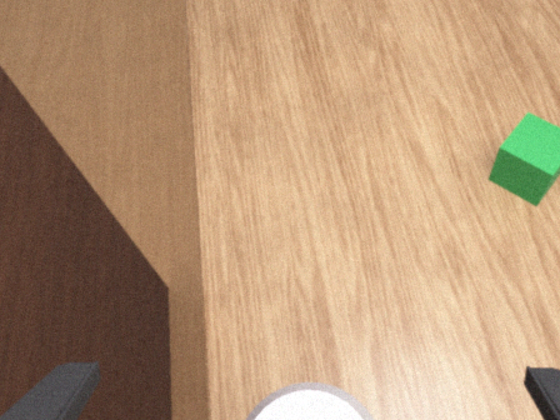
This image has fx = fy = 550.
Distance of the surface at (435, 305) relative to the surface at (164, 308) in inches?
39.7 inches
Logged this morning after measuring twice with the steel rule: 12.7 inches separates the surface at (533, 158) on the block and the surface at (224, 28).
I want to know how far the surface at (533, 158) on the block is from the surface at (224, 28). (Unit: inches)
12.7 inches
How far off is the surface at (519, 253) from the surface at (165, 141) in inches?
57.1 inches
